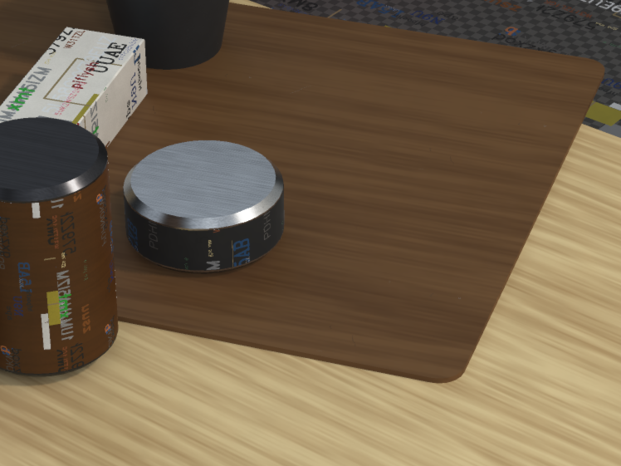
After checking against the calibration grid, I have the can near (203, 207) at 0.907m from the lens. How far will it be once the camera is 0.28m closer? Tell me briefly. That would be 0.627m.
